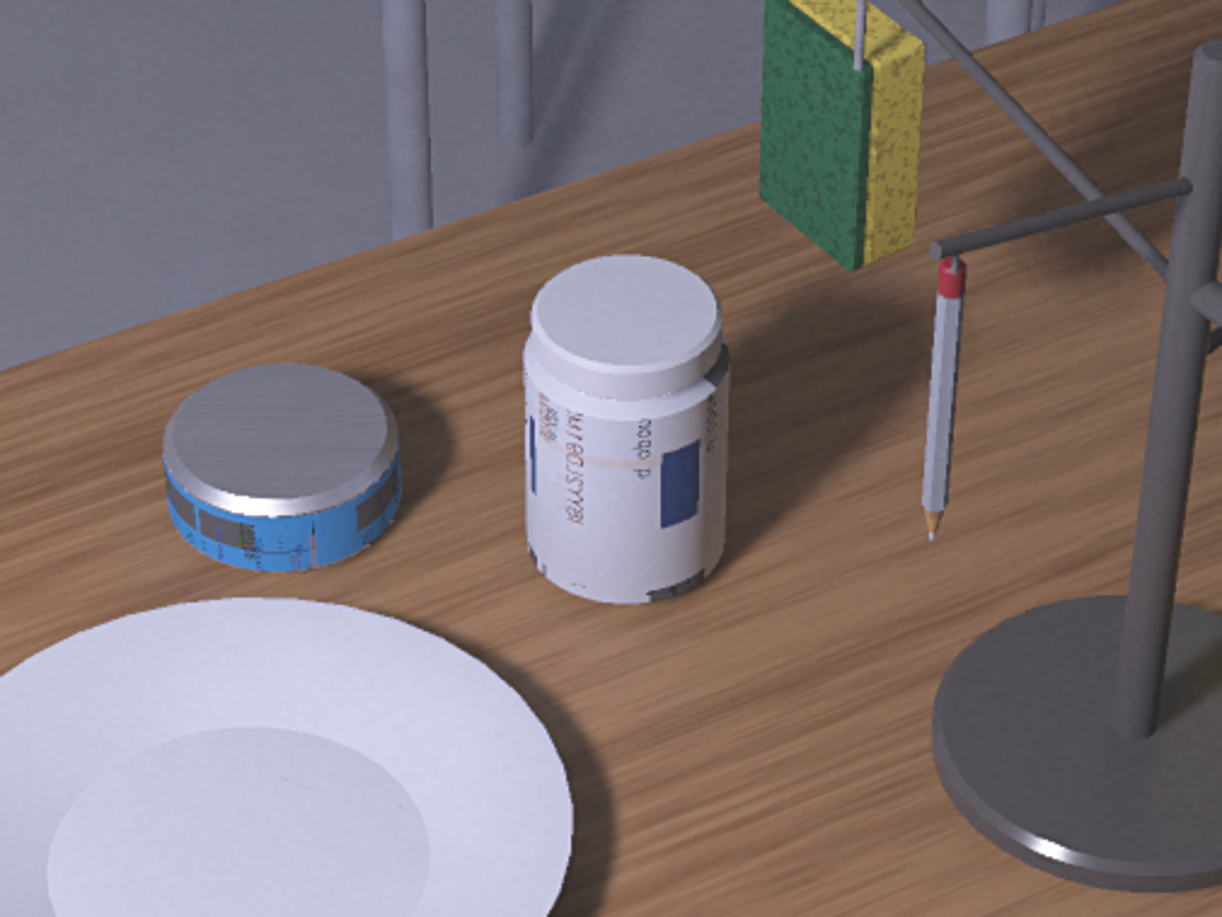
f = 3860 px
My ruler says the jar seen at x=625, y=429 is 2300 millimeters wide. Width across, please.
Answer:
It looks closer to 69 millimeters, so I'd double-check that 2300 millimeters.
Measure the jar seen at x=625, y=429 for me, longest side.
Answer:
123 millimeters
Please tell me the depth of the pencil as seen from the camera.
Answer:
1131 millimeters
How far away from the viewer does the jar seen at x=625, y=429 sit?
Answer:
1306 millimeters
